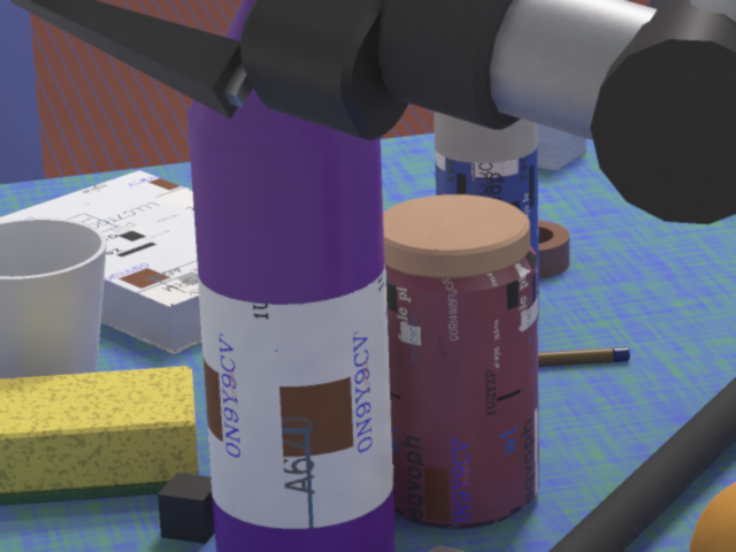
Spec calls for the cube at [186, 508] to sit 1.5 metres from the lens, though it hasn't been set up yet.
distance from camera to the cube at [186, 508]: 1.3 metres
